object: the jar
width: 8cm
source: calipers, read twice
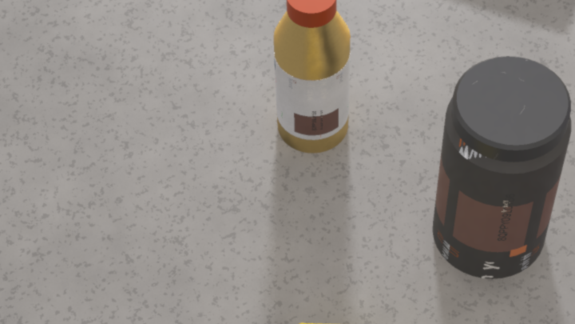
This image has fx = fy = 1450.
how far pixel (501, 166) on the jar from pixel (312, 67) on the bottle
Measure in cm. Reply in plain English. Measured in 3D, the distance from pixel (501, 166) on the jar to pixel (312, 67) on the bottle is 16.9 centimetres.
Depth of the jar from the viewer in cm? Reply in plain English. Relative to the camera, the jar sits at a depth of 92.6 centimetres.
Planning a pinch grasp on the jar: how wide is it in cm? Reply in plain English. Width-wise, the jar comes in at 8 centimetres.
